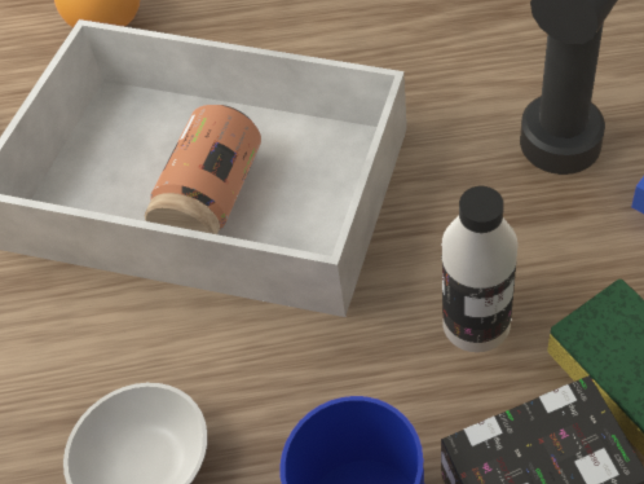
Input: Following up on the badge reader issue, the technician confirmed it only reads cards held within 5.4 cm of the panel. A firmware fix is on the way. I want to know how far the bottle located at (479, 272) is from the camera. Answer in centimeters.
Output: 69.4
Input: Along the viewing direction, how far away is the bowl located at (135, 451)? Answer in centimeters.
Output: 72.1
